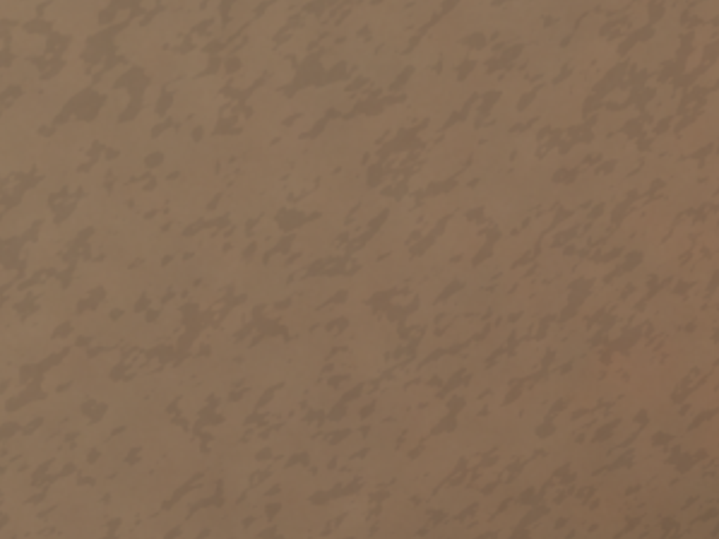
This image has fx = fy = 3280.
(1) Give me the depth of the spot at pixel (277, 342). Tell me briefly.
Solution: It's roughly 322 mm from the lens.
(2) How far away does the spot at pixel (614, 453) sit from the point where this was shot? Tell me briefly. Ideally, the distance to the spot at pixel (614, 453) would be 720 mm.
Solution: About 380 mm.
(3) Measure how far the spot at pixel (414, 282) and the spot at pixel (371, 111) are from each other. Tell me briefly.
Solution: It's about 30 mm.
